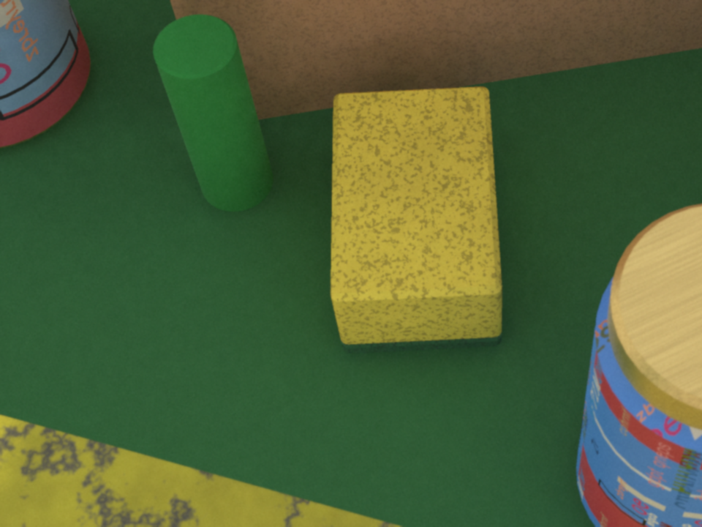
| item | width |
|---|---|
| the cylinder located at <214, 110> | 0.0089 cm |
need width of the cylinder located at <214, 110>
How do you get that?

0.0089 cm can't be right, so I'll go by the picture.
Depth ≈ 43.5 cm
Endpoints: (177, 123), (253, 102)
Size in pixels = √((253 - 177)² + (123 - 102)²) = 79 px
Focal length ≈ 1260 px
Actual size = depth × size in pixels / focal length = 43.5 × 79 / 1260 = 2.7 cm
